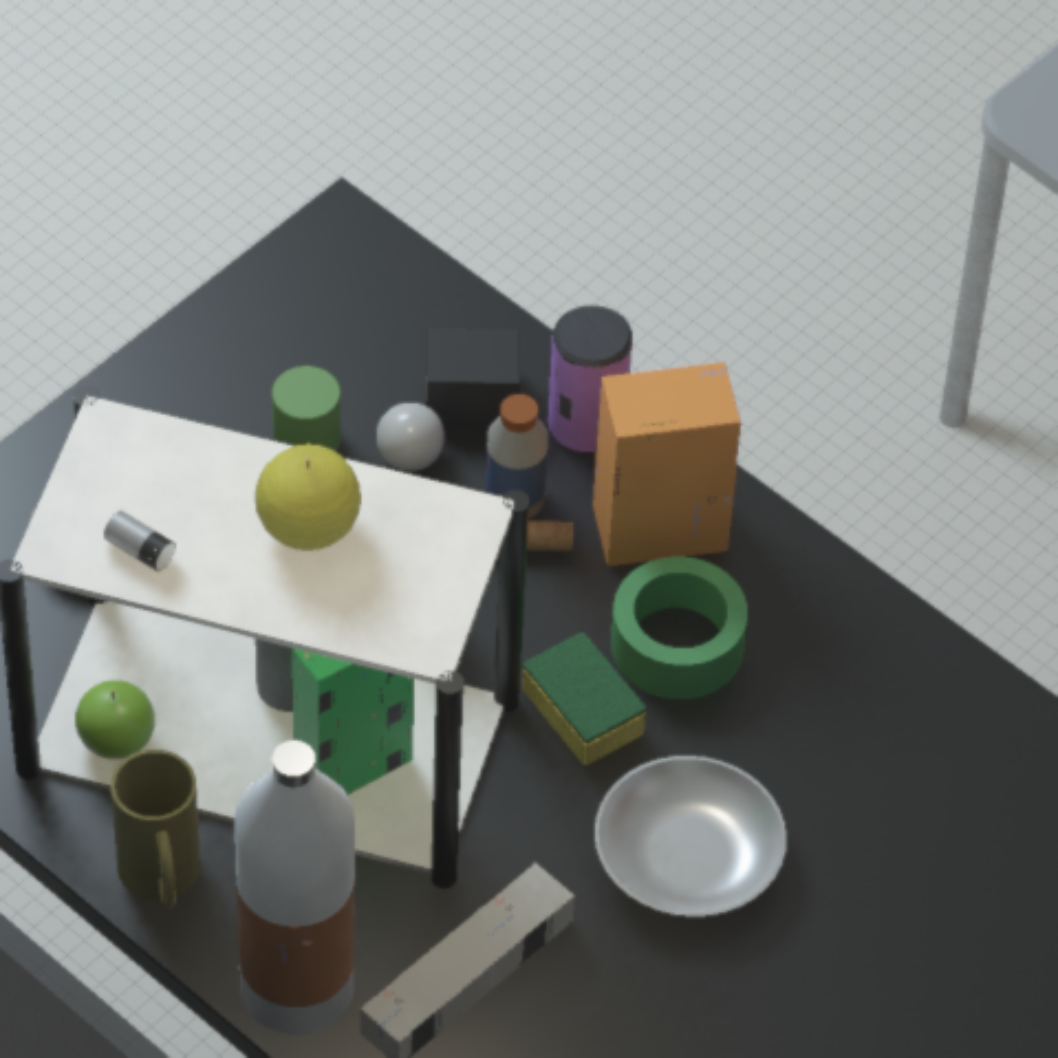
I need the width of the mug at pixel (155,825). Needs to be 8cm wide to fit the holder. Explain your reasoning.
Depth ~ 358.9 cm
Edges: (116, 831), (197, 825)
Size in the image = sqrt((197 - 116)**2 + (831 - 825)**2) = 81 px
Focal length ~ 4670 px
Real size = depth * size in the image / focal length = 358.9 * 81 / 4670 = 6.2 cm
